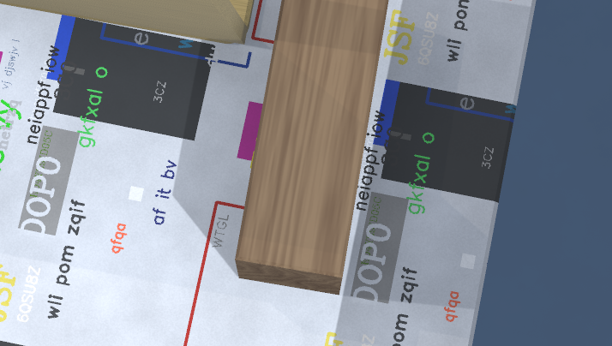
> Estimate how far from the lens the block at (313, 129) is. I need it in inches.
Its depth is about 29.1 in.
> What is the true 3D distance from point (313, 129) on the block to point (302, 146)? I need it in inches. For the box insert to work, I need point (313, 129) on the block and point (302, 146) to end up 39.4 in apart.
They're about 0.4 in apart.
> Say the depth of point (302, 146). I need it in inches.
The depth is 29 in.
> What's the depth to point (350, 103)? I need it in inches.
Its depth is about 29.2 in.
